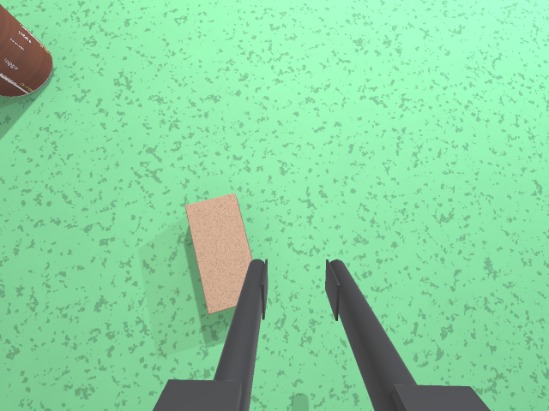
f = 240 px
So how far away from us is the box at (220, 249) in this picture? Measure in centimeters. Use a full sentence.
The box at (220, 249) sits 21.6 centimeters from the camera.
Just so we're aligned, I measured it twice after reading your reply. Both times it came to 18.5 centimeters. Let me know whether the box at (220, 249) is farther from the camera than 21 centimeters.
No
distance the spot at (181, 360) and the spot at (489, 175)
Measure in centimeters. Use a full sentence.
Going straight from the spot at (181, 360) to the spot at (489, 175) covers 33.4 centimeters.
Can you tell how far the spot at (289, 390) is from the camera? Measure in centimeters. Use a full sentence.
The camera sees the spot at (289, 390) at a depth of 19.4 centimeters.
